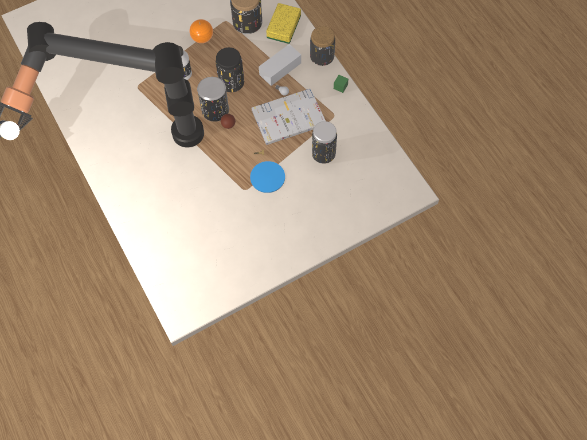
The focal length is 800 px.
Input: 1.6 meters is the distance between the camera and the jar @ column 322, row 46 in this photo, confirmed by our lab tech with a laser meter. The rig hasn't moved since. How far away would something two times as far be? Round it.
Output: 3.2 meters.
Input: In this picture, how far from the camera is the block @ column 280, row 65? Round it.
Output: 1.6 meters.
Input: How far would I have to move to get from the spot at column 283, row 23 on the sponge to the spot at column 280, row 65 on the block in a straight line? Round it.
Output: 0.1 meters.
